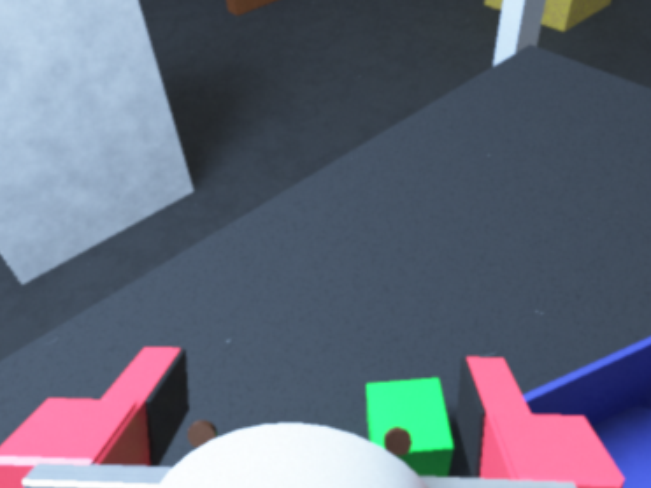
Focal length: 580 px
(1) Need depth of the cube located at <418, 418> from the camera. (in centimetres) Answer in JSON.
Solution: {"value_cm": 29.4}
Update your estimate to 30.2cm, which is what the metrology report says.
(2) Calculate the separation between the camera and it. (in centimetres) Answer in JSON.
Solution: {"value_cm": 30.2}
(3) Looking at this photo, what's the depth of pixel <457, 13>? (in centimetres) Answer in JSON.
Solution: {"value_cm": 230.6}
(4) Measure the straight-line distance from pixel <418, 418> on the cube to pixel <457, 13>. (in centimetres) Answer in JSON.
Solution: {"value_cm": 230.8}
